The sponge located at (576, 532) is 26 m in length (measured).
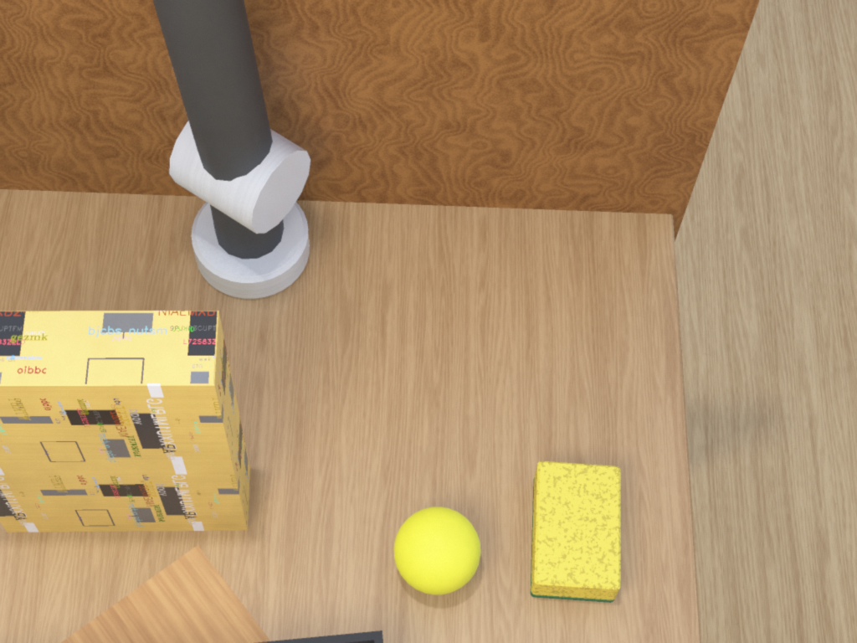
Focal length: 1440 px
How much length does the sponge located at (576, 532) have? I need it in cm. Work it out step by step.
26 m can't be right, so I'll go by the picture.
Depth ≈ 112.6 cm
Edge pixels: (575, 599), (579, 464)
Span in pixels = √((579 - 575)² + (599 - 464)²) = 135 px
Real span = depth · span in pixels / focal length = 112.6 · 135 / 1440 = 10.6 cm
